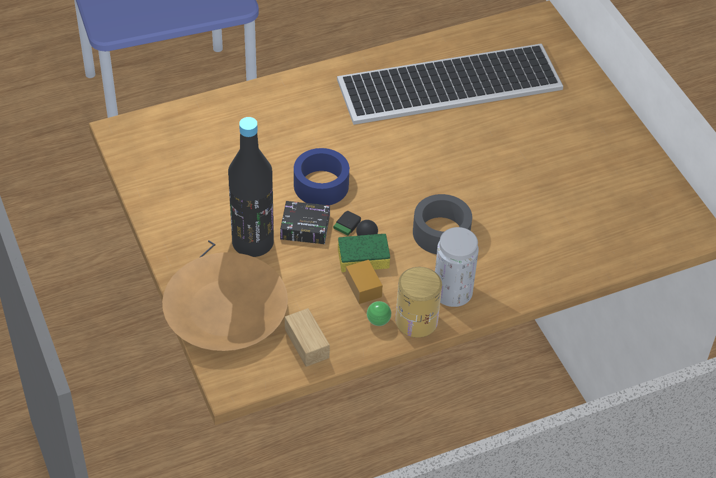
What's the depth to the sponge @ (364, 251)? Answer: About 2.64 meters
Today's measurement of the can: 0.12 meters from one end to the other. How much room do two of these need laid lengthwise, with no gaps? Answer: 0.24 meters
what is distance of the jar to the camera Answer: About 2.41 meters
